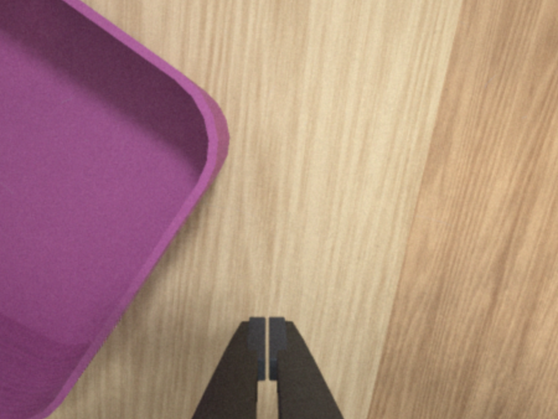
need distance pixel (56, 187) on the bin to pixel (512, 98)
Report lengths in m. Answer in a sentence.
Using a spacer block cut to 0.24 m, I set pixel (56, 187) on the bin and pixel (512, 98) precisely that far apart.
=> The Euclidean distance from pixel (56, 187) on the bin to pixel (512, 98) measures 0.24 m.
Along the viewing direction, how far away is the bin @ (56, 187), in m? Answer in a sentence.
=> The distance from the camera to the bin @ (56, 187) is 0.174 m.
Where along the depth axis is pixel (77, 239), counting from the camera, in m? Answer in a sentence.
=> The camera depth at pixel (77, 239) is 0.18 m.
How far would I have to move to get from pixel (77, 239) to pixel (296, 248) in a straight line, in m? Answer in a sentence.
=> The segment joining pixel (77, 239) and pixel (296, 248) has a length of 0.119 m.
